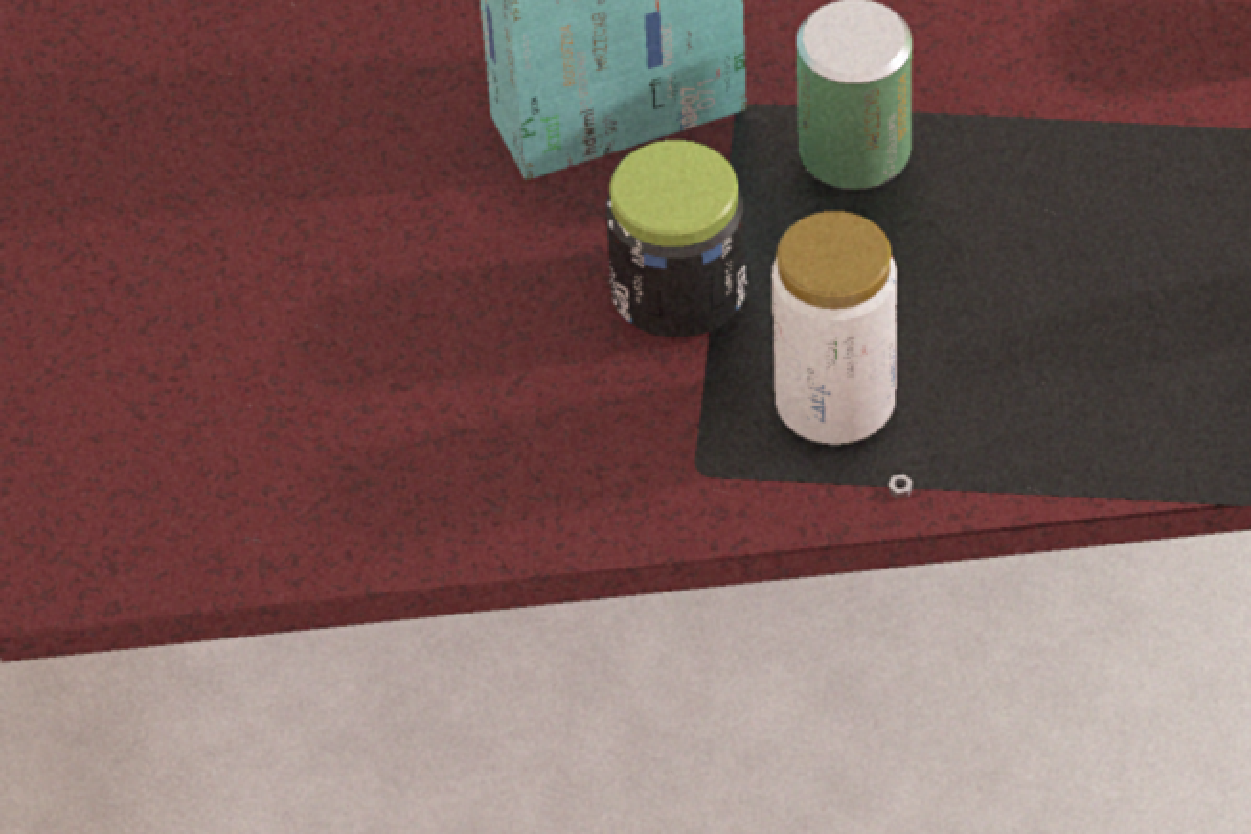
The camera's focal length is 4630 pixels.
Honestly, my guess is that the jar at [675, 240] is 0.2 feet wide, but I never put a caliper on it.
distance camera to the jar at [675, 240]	9.5 feet
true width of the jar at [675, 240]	0.3 feet
